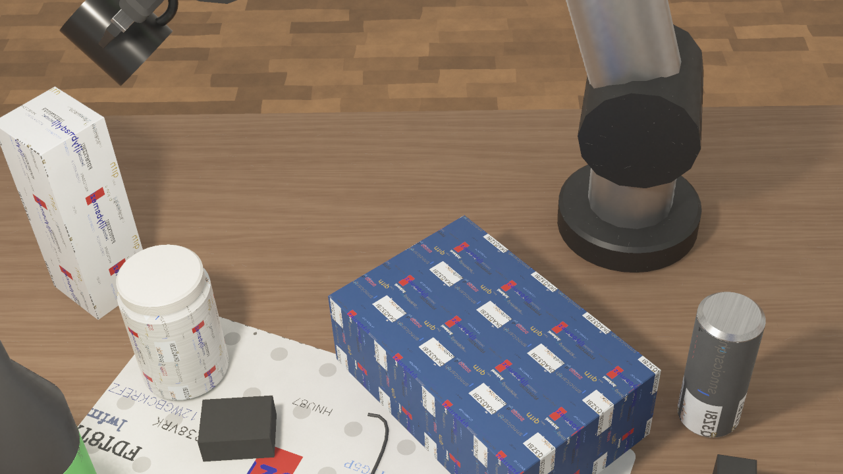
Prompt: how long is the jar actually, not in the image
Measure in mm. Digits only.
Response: 141

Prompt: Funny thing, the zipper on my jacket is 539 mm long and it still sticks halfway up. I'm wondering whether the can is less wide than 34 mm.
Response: no

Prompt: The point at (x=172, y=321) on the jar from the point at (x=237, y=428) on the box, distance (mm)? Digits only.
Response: 107

